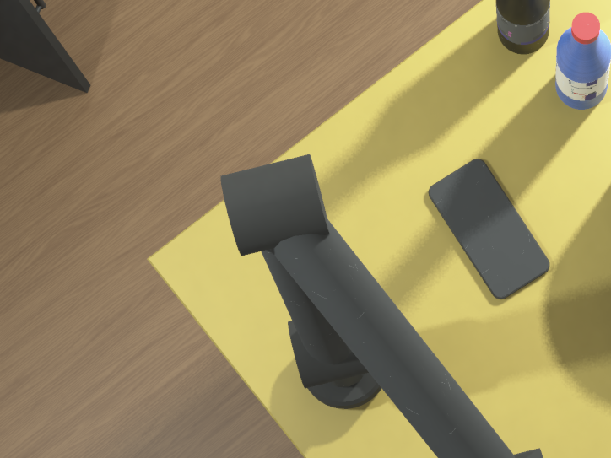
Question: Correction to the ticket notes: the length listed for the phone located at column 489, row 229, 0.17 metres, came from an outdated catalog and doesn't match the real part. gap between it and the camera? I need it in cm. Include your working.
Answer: Physical size ≈ 15.4 cm
Opposite edges: (452, 172), (525, 284)
Apparent size = √((525 − 452)² + (284 − 172)²) = 134 px
Focal length ≈ 2300 px
Distance from the camera = focal length × physical size / apparent size = 2300 × 15.4 / 134 = 264.3 cm
